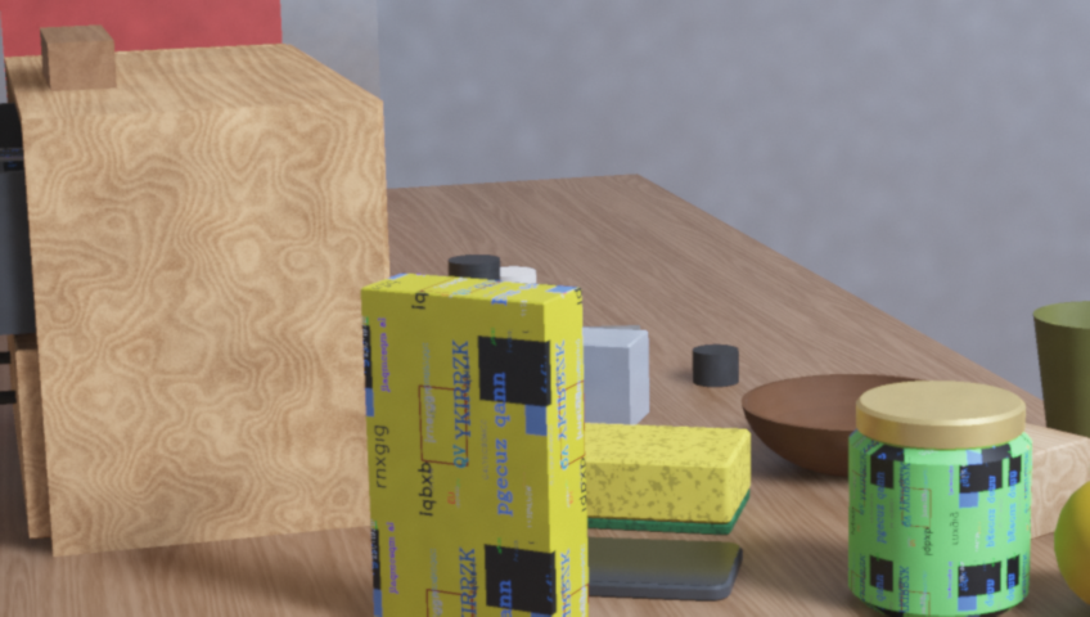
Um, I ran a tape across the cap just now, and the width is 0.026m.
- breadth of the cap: 0.026m.
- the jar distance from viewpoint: 0.933m.
